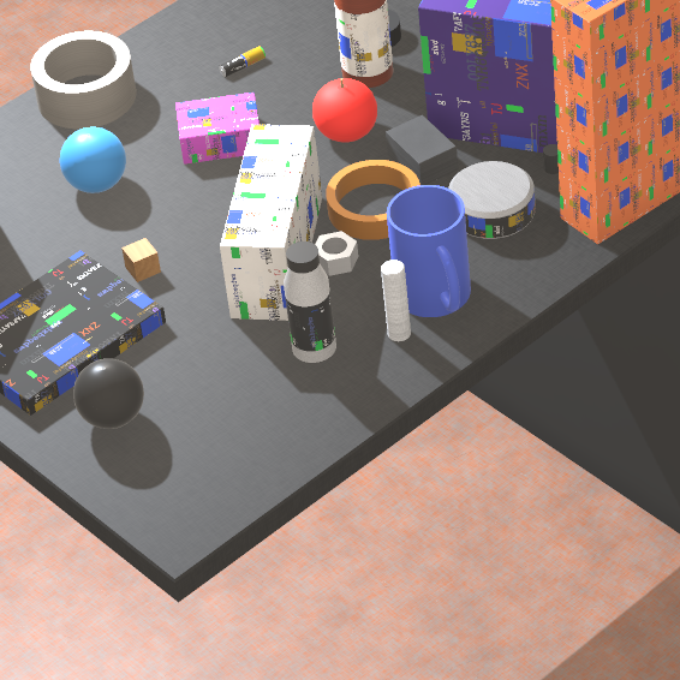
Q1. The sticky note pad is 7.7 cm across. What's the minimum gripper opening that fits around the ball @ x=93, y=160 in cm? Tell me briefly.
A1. Somewhere near 6 centimetres.

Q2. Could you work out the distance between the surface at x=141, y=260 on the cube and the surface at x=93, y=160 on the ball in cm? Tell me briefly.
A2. 13 centimetres or so.

